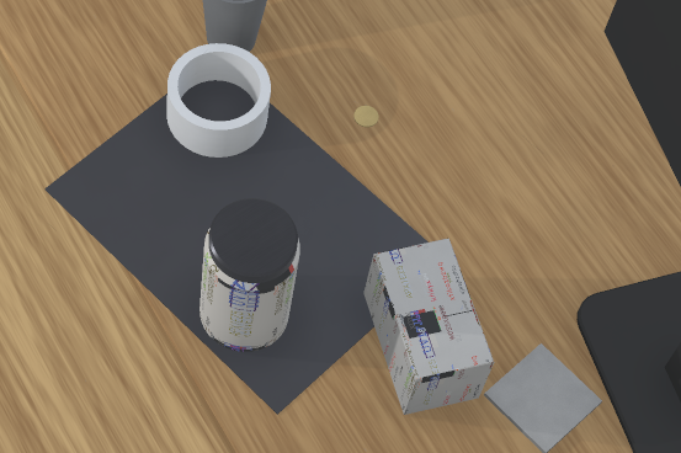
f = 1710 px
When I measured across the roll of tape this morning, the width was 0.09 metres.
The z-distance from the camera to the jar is 1.33 metres.
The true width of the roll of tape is 0.09 metres.
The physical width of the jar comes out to 0.07 metres.
